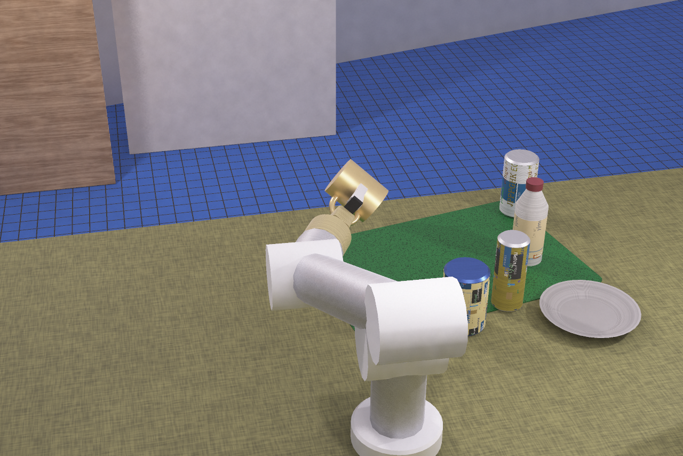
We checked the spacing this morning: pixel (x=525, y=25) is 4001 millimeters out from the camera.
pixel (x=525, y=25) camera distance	4001 millimeters
